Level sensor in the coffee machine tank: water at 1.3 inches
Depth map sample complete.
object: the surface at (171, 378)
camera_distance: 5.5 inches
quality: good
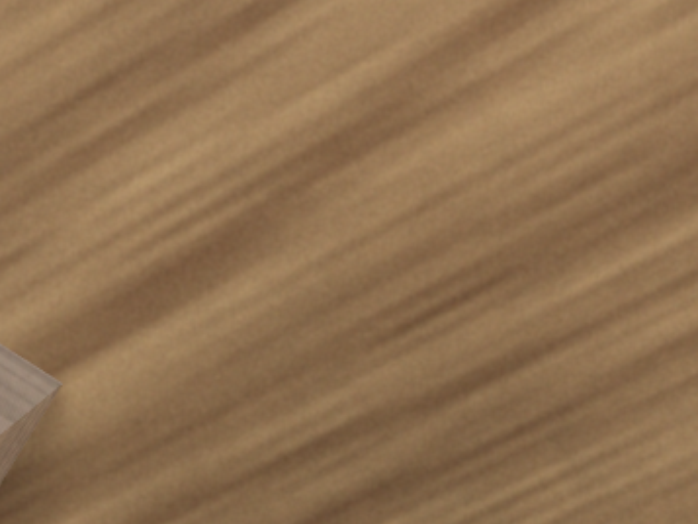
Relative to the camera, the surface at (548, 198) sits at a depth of 5 inches.
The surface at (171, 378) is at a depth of 5.5 inches.
